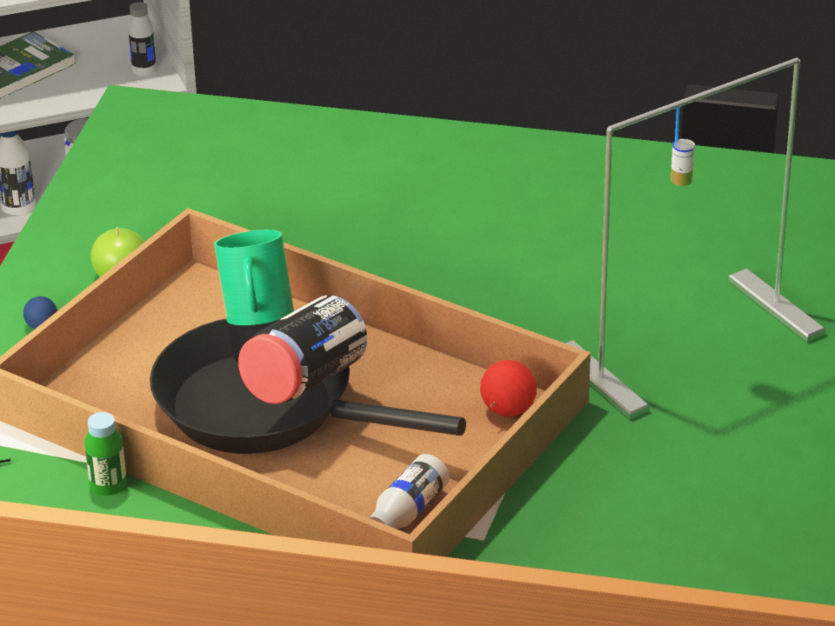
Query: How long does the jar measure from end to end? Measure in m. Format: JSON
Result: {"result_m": 0.16}
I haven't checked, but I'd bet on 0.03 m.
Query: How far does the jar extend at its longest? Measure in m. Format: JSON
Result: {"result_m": 0.16}
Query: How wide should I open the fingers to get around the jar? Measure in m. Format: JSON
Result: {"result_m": 0.09}
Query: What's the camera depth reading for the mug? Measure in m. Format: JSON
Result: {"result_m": 3.06}
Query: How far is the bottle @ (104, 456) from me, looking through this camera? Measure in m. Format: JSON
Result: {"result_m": 2.88}
